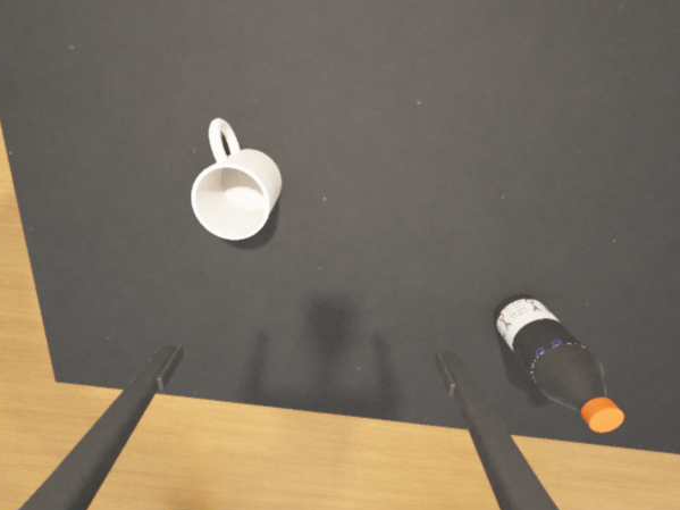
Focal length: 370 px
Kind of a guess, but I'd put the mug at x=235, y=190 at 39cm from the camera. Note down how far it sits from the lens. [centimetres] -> 43.8
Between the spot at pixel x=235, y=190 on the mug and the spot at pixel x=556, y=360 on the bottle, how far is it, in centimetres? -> 39.6
